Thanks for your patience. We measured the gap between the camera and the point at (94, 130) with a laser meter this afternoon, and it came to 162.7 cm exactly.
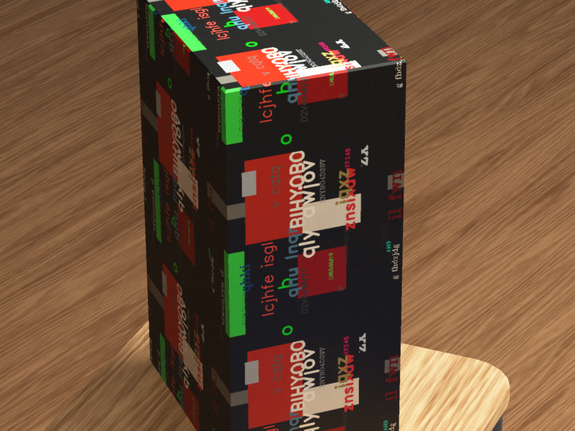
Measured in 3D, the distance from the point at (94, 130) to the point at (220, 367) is 79.8 cm.
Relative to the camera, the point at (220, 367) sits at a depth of 84.4 cm.
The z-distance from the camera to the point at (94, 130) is 162.7 cm.
